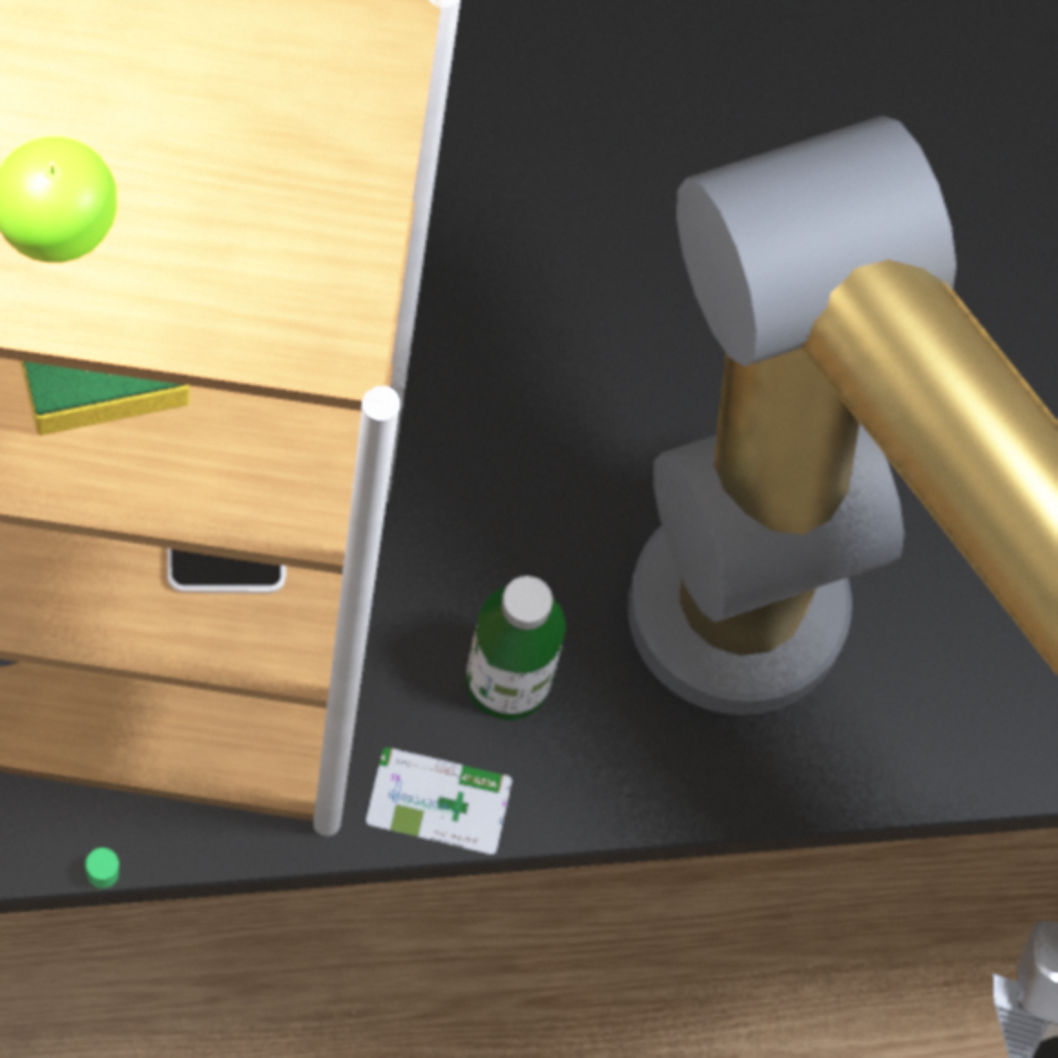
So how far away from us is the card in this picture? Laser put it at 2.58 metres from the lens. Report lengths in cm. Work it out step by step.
Depth ≈ 258.0 cm (given)
Answer: 258.0 cm
